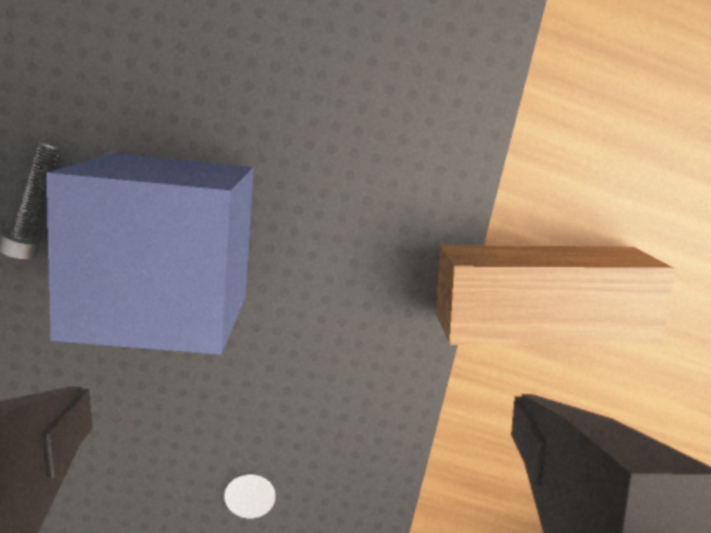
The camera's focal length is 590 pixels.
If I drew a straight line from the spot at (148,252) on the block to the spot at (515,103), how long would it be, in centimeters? 15.5
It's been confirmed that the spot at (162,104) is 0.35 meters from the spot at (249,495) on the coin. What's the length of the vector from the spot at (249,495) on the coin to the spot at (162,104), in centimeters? 35
